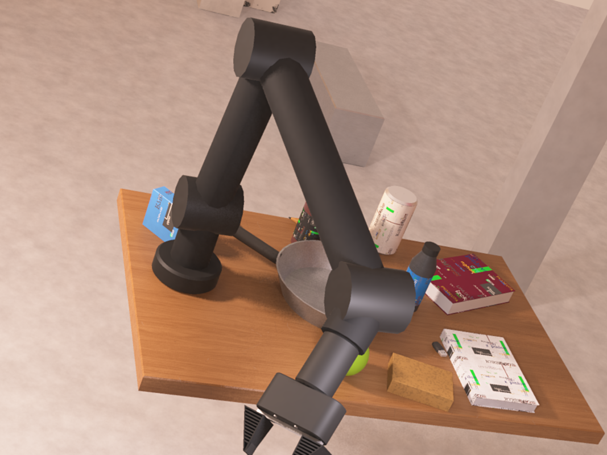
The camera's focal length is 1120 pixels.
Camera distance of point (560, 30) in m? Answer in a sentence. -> Point (560, 30) is at a depth of 6.32m.
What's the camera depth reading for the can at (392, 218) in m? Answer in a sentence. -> Seen from the camera, the can at (392, 218) lies at a depth of 2.11m.
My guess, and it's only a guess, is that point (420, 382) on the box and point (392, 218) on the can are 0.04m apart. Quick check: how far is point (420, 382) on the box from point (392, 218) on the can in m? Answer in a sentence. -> Measured point to point, point (420, 382) on the box and point (392, 218) on the can are 0.41m apart.
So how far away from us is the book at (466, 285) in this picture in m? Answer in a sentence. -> The depth of the book at (466, 285) is 2.1m.
